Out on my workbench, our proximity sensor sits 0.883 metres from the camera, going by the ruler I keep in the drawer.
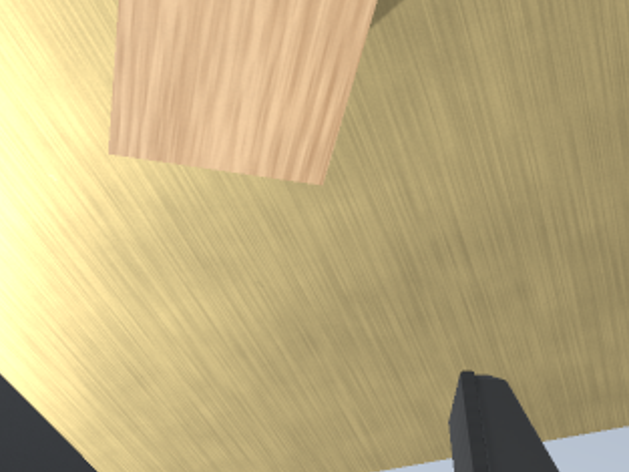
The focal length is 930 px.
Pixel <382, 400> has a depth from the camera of 0.366 metres.
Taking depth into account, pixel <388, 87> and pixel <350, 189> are 0.04 metres apart.
